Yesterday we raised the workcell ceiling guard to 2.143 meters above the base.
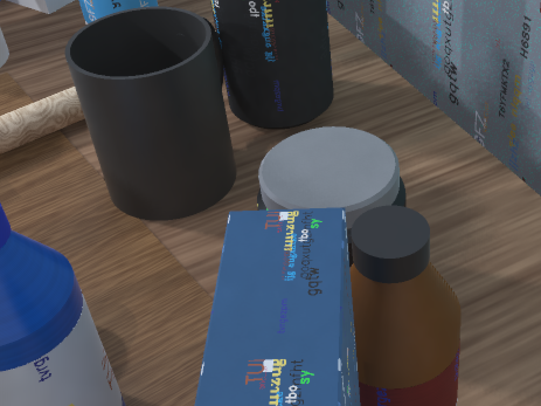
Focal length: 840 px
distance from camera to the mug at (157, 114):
0.499 meters
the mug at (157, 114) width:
0.085 meters
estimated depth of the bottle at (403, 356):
0.326 meters
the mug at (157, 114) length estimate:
0.138 meters
